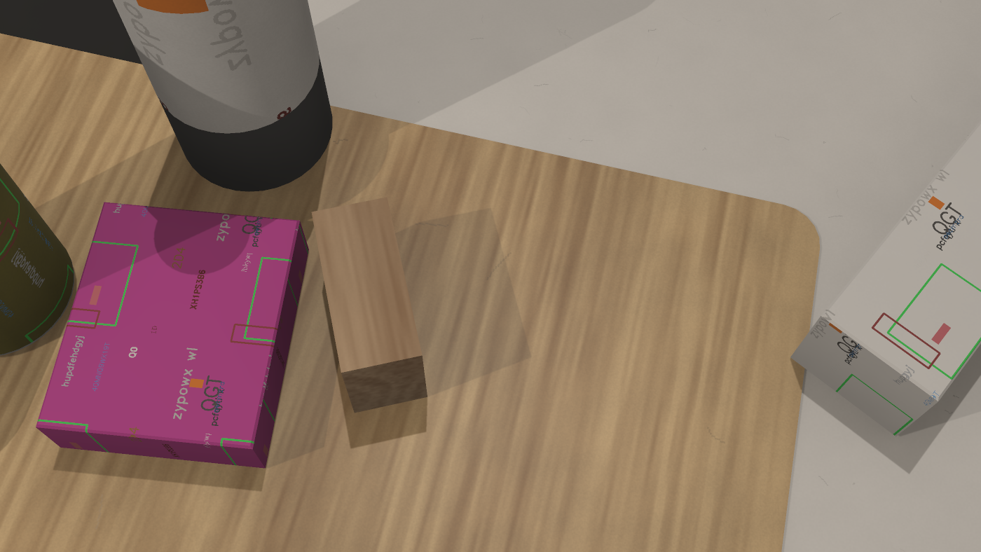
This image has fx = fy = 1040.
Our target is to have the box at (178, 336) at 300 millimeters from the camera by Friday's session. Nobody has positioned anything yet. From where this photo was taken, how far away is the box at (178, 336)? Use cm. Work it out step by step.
Physical size ~ 7.3 cm
Endpoints: (70, 312), (287, 355)
Size in pixels = sqrt((287 - 70)**2 + (355 - 312)**2) = 221 px
Distance from the camera = focal length * physical size / size in pixels = 1040 * 7.3 / 221 = 34.4 cm
